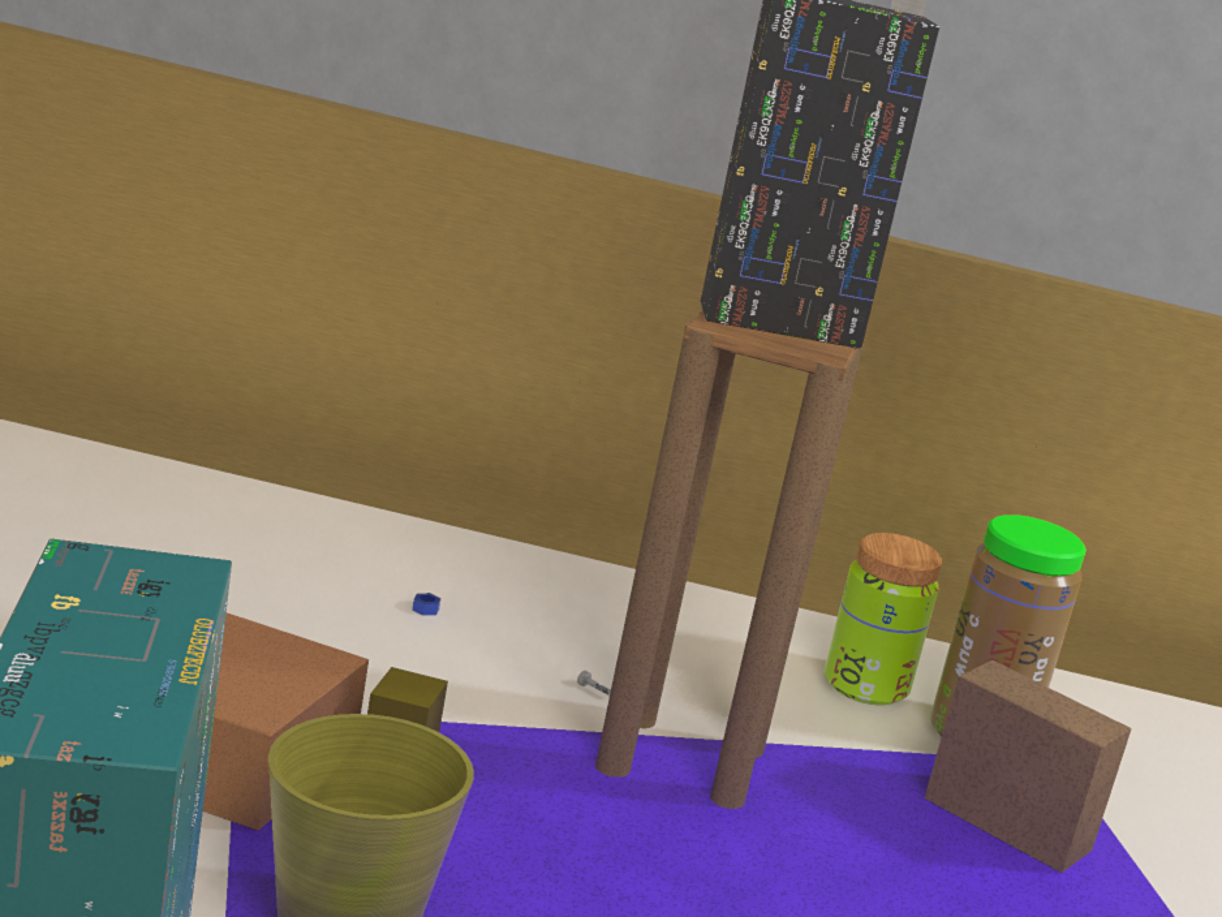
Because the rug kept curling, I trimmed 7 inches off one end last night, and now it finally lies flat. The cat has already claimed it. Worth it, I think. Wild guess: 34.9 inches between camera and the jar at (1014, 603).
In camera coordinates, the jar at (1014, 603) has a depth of 43.1 inches.
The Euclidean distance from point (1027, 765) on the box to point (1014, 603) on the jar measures 4.5 inches.
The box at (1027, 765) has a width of 4.1 inches.
